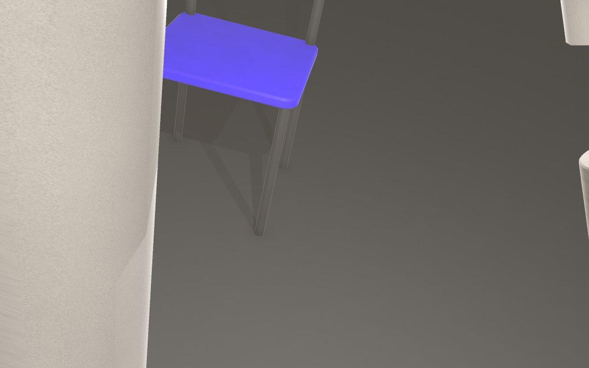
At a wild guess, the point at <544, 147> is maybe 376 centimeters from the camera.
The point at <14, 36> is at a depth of 16 centimeters.
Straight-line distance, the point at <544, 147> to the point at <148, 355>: 195 centimeters.
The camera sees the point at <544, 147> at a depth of 270 centimeters.
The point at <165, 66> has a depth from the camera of 164 centimeters.
